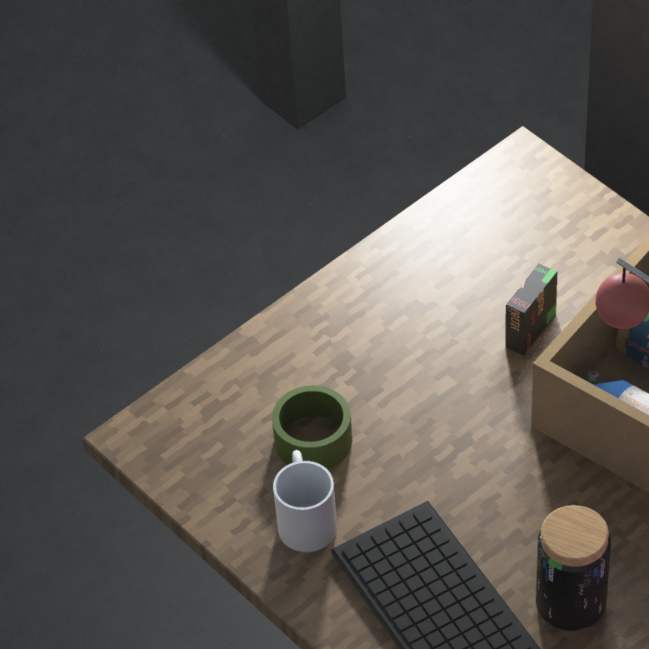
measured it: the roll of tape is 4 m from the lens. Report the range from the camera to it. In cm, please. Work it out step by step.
Distance from the camera = 400.0 cm (as stated)
So the depth is 400.0 cm.
